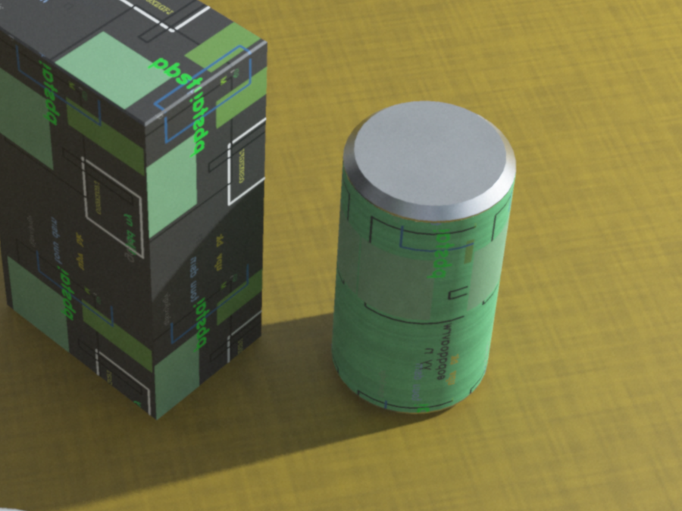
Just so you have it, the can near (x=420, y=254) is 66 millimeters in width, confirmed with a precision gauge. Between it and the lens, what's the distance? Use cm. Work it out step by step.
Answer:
True size ~ 6.6 cm (from the question)
Edge pixels: (338, 245), (501, 269)
Size in pixels = sqrt((501 - 338)**2 + (269 - 245)**2) = 165 px
Focal length ~ 1910 px
Distance = focal length * true size / size in pixels = 1910 * 6.6 / 165 = 76.4 cm
